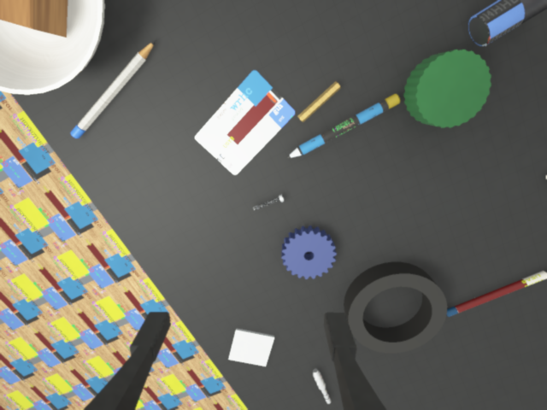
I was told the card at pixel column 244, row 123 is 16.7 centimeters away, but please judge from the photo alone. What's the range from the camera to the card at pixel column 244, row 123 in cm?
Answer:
~29.3 centimeters
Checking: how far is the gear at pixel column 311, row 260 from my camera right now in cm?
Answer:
~32.9 centimeters
